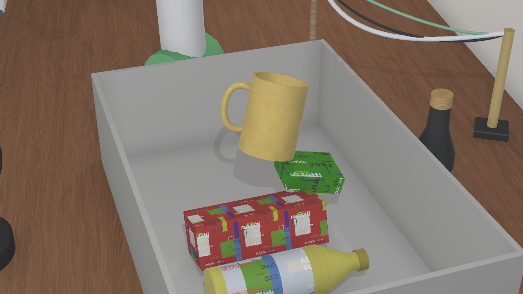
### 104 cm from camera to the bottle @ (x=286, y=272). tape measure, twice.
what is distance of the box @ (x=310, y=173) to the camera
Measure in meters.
1.182

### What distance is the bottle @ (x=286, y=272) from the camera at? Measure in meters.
1.04

